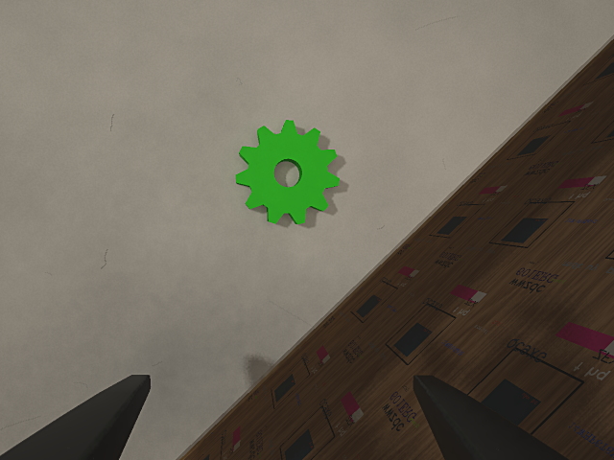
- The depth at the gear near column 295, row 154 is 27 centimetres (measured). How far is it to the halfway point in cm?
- 13.5 centimetres
